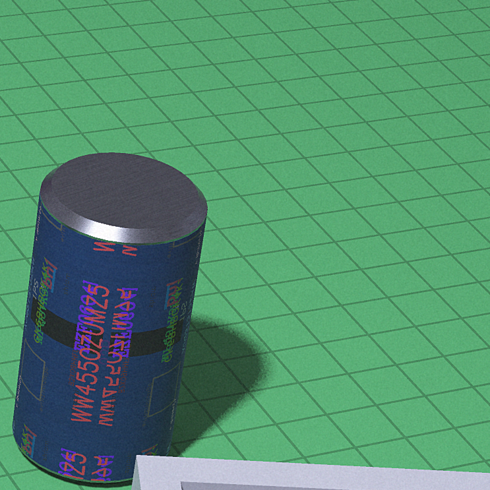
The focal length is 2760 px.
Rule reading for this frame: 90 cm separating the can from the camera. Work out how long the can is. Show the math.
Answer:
Depth = 90.0 cm (your figure)
Edges: (83, 483), (130, 154)
Apparent span = √((130 − 83)² + (483 − 154)²) = 332 px
True span = depth × apparent span ÷ focal length = 90.0 × 332 ÷ 2760 = 10.8 cm
